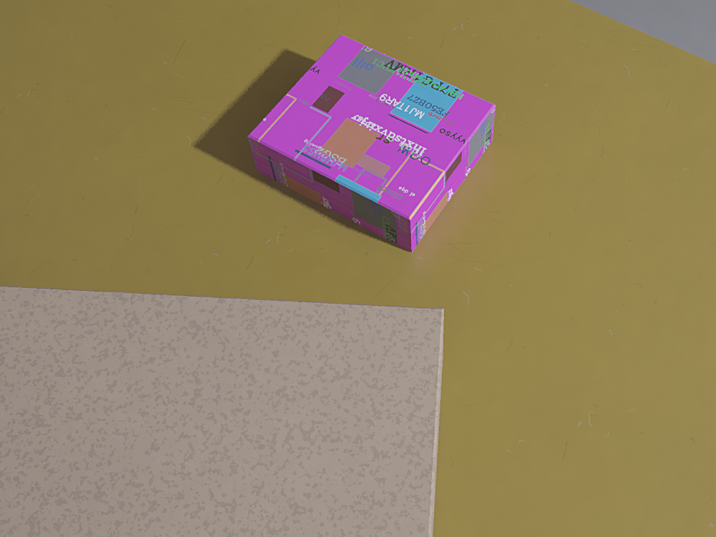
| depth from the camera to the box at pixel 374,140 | 38.5 cm |
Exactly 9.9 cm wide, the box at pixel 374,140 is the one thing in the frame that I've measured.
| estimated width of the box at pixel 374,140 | 9.9 cm |
